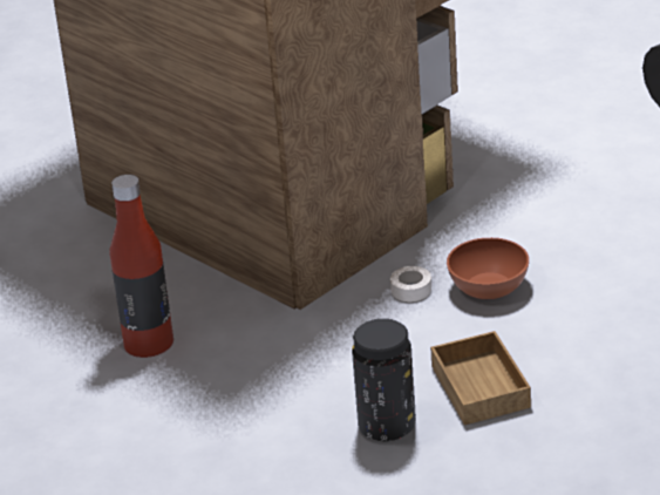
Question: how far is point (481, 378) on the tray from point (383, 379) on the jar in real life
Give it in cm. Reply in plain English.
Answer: roughly 18 centimetres

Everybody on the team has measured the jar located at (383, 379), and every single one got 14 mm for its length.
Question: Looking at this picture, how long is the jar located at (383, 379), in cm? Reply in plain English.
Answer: That 14 mm doesn't fit this picture. I'd estimate 14 centimetres.

